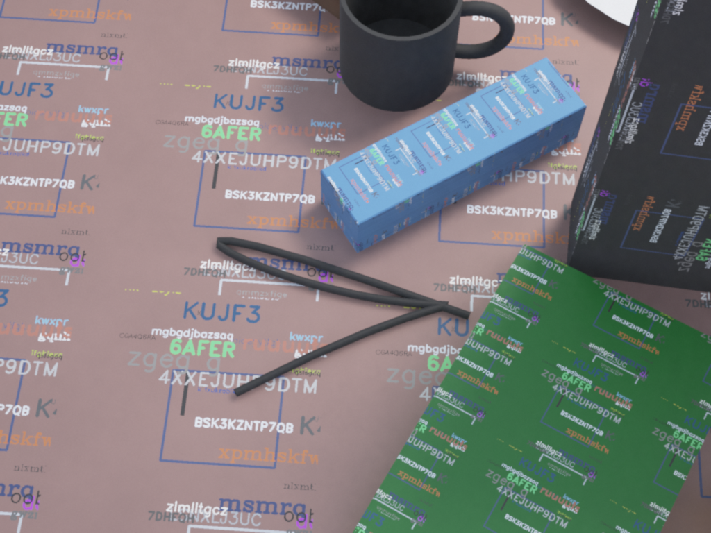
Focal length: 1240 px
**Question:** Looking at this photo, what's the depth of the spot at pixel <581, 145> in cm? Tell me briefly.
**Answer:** Roughly 82.6 cm from the viewpoint.

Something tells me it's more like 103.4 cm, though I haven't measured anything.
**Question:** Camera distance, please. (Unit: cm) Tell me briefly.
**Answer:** The spot at pixel <581, 145> sits about 82.6 cm away.

